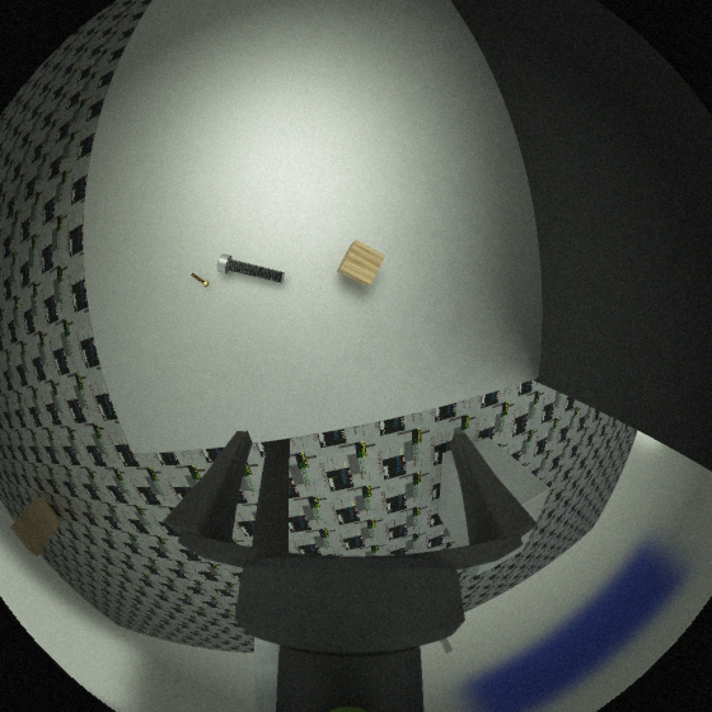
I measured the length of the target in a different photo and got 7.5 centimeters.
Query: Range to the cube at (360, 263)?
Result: 31 centimeters
